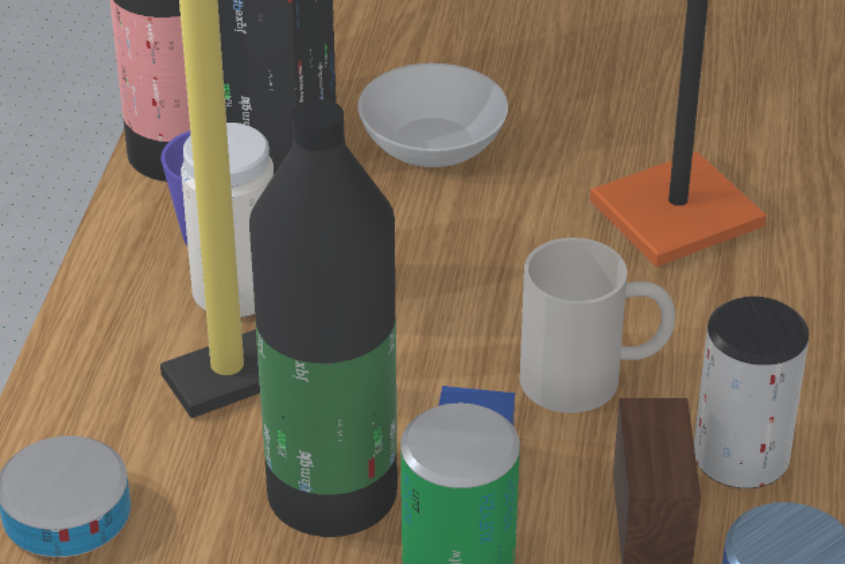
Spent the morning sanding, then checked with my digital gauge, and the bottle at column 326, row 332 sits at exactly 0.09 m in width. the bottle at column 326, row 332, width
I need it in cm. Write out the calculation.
True size = 9.0 cm (given)
Answer: 9.0 cm
